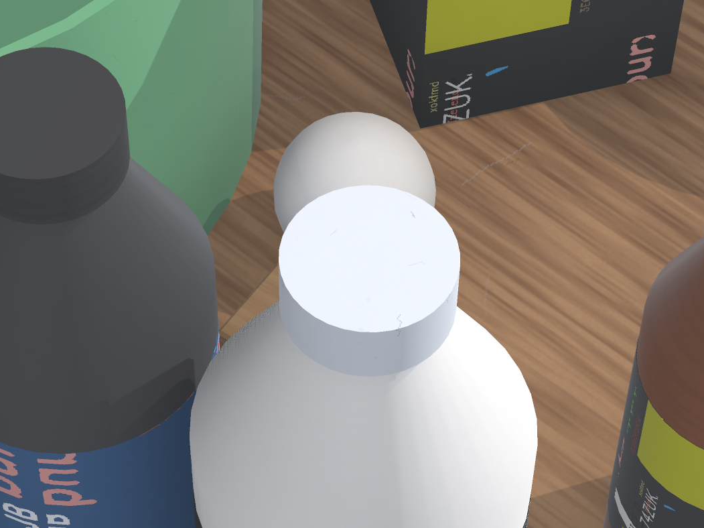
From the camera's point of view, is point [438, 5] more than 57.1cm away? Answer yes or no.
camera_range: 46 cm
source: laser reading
no
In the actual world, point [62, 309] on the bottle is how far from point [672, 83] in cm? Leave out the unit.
19.1
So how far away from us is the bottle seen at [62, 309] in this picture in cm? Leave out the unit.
34.1
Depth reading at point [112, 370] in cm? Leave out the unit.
34.8
